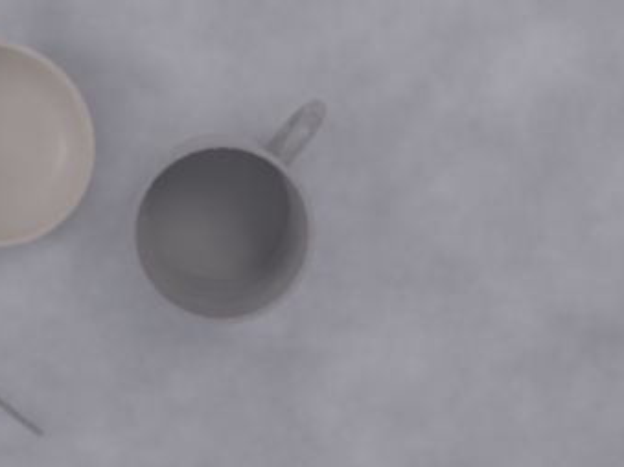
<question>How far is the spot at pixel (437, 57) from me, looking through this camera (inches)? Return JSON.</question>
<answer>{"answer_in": 17.5}</answer>
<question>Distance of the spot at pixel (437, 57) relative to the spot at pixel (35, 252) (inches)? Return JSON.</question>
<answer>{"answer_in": 9.9}</answer>
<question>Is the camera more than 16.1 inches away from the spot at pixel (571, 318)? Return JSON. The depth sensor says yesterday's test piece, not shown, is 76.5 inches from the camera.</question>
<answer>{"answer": true}</answer>
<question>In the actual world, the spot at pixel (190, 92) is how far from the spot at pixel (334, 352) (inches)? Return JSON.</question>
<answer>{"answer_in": 6.8}</answer>
